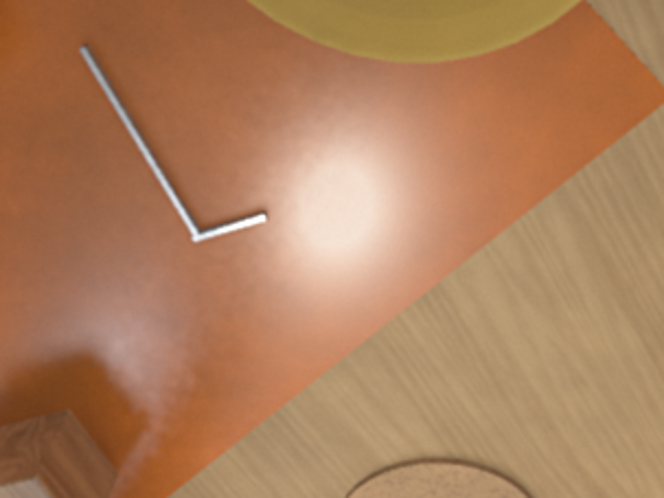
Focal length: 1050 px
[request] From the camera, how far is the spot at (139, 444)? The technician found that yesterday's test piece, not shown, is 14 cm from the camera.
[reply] approximately 50 cm
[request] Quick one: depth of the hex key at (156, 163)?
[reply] approximately 41.2 cm
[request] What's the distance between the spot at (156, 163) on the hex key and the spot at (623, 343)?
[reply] approximately 20 cm
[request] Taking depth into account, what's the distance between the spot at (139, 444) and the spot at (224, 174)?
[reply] approximately 15.2 cm
